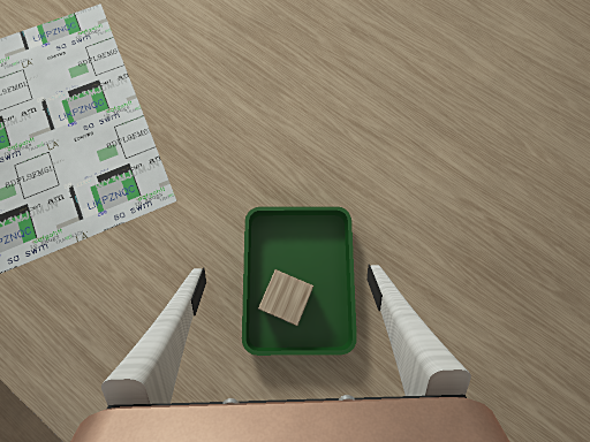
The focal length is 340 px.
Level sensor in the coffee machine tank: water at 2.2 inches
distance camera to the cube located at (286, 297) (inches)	12.9
